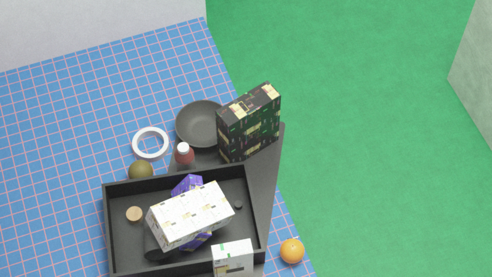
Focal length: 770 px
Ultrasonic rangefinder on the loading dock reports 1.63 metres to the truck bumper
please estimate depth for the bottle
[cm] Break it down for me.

Actual size ≈ 5.1 cm
Edges: (174, 157), (194, 154)
Size in the image = √((194 - 174)² + (157 - 154)²) = 20 px
Distance = focal length × actual size / size in the image = 770 × 5.1 / 20 = 196.3 cm
